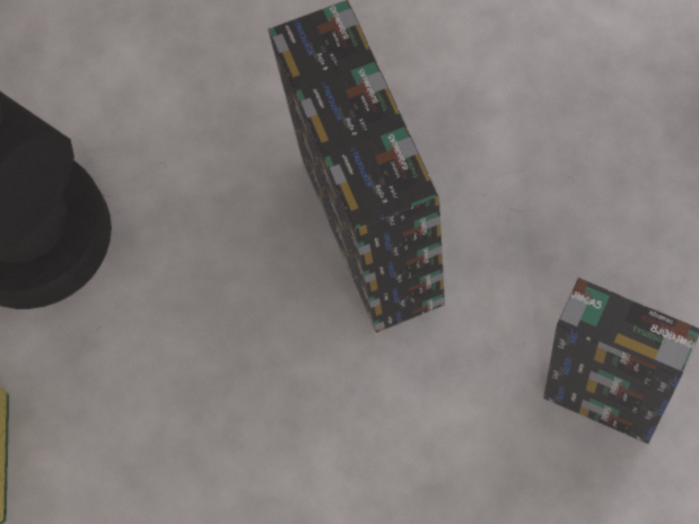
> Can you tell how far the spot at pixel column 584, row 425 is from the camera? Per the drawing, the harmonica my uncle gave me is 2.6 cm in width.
106.9 cm
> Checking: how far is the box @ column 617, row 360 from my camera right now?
92.1 cm
